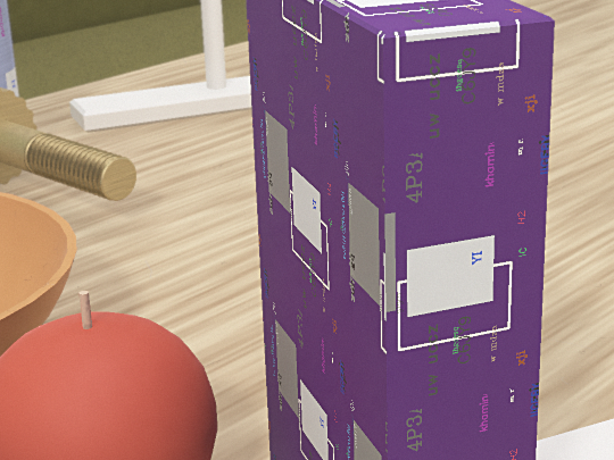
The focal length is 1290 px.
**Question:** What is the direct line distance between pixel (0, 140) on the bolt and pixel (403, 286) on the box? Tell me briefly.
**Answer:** Around 37.9 centimeters.

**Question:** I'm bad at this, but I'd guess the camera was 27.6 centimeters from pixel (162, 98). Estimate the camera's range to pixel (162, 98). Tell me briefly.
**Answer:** Depth: 72.3 centimeters.

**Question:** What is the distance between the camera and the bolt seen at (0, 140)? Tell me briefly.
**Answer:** Around 60.3 centimeters.

